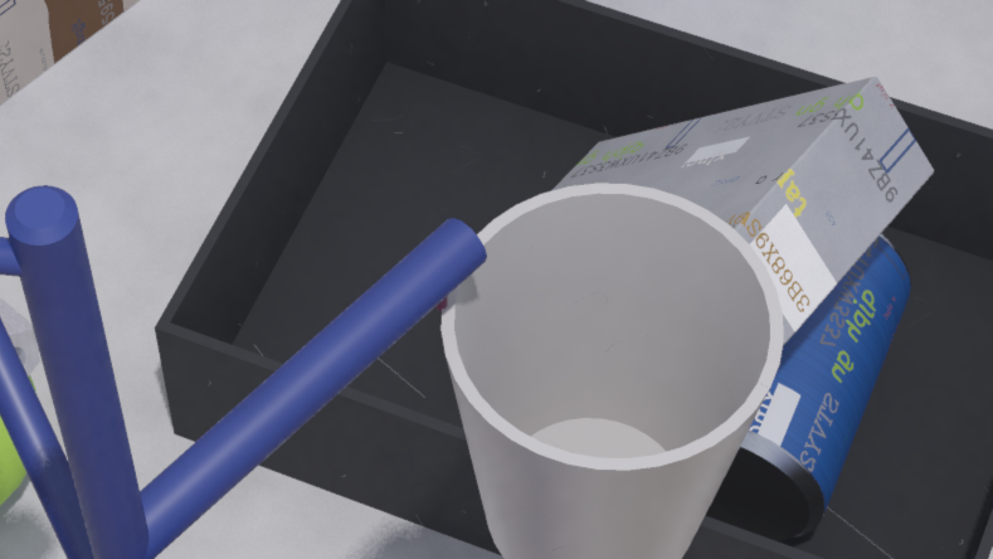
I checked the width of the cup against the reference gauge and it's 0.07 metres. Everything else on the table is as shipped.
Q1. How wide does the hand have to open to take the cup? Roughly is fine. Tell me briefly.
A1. 0.07 metres

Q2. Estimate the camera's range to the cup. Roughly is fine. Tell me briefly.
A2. It's 0.59 metres away.

